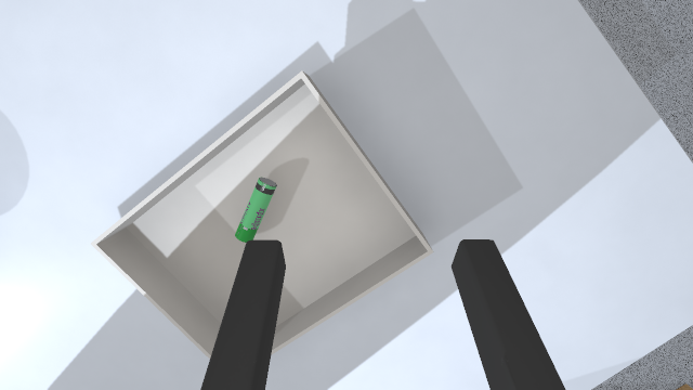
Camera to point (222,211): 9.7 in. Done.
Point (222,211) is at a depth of 9.7 in.
